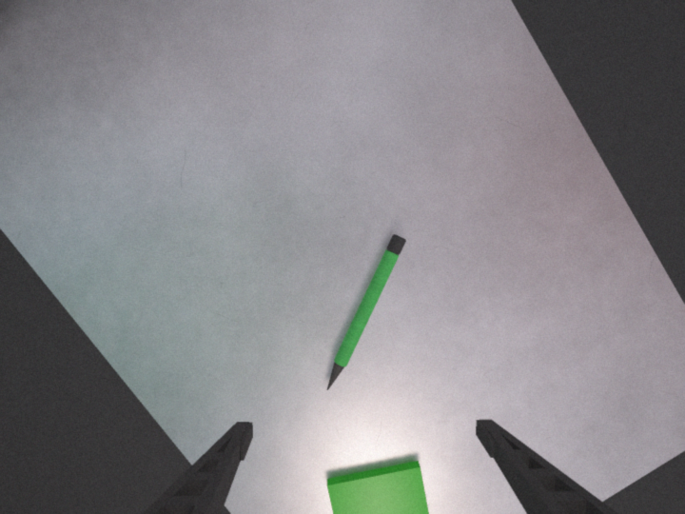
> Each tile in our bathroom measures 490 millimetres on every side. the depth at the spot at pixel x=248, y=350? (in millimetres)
around 270 millimetres
